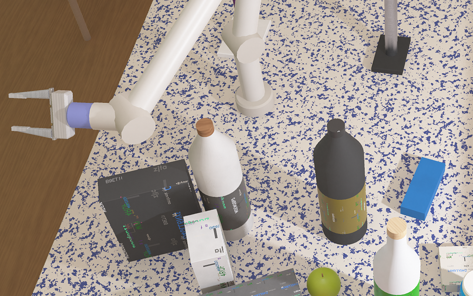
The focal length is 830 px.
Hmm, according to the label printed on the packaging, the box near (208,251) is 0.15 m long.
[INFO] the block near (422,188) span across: 0.05 m.
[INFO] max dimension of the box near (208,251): 0.15 m.
